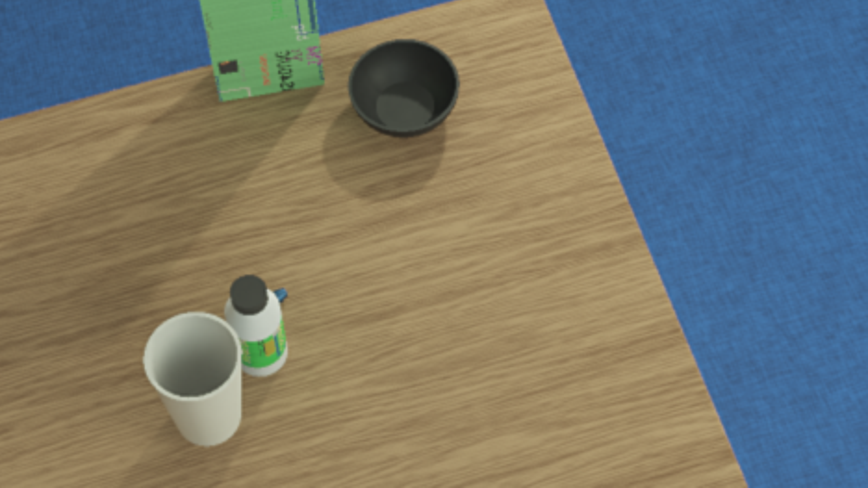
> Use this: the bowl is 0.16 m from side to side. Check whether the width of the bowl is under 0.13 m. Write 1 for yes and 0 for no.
0
